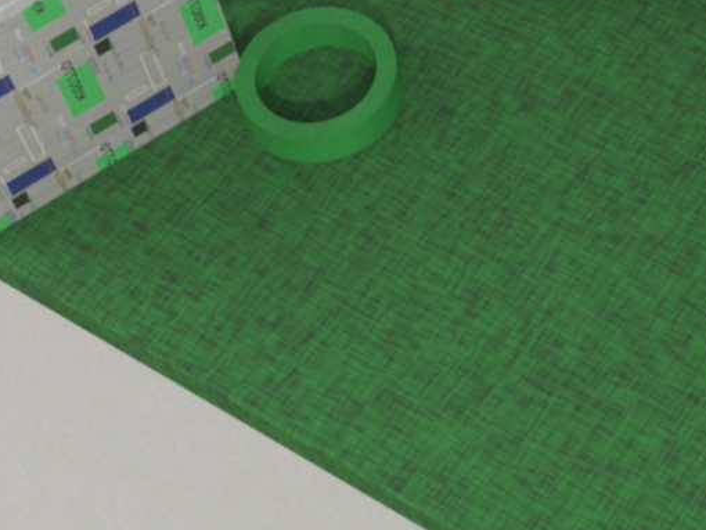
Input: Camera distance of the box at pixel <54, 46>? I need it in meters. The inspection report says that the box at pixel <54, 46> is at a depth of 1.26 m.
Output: 1.26 m
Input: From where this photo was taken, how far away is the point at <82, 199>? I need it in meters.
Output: around 1.35 m
